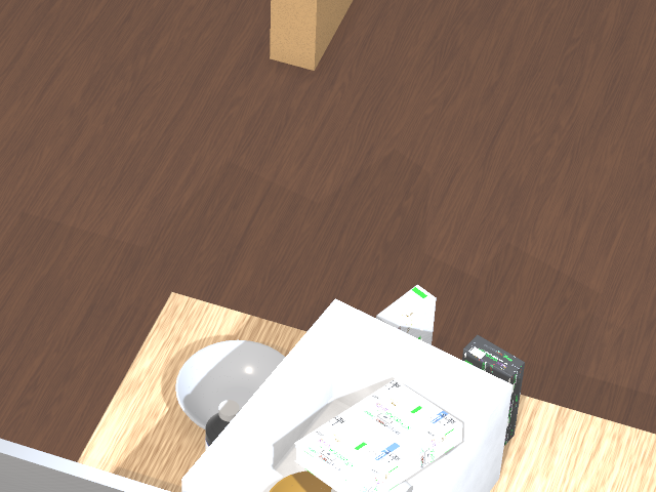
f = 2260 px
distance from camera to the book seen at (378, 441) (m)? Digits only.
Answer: 3.2
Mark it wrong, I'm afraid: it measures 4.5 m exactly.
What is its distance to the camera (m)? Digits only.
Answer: 4.5
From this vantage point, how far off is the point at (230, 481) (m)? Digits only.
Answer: 4.6
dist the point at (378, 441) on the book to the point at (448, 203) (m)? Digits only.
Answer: 2.4
